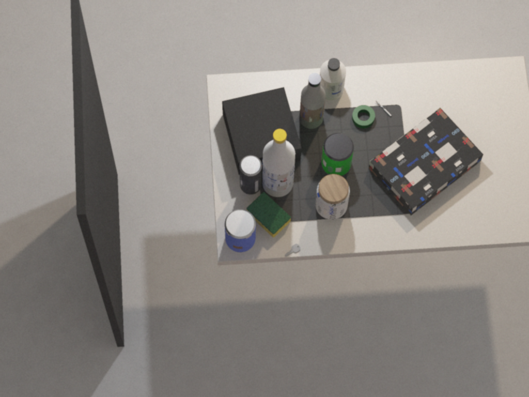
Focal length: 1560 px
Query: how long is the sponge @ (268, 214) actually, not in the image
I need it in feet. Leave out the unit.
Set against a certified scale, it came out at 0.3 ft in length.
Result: 0.3
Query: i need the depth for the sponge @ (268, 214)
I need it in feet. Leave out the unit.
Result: 11.5
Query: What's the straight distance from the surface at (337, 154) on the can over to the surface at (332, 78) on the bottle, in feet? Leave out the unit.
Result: 0.6
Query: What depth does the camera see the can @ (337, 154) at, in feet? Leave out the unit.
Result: 11.4
